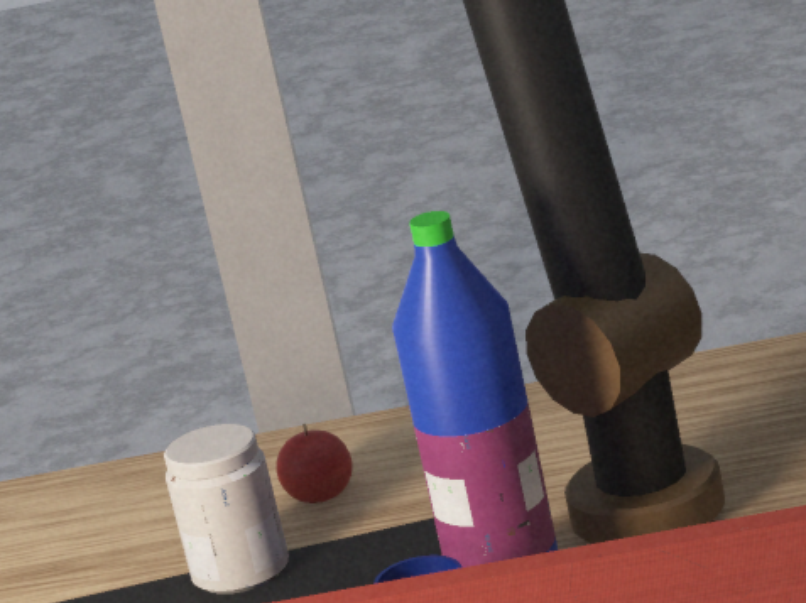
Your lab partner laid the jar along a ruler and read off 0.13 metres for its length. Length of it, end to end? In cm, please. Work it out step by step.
True size = 13.0 cm (given)
So the length is 13.0 cm.
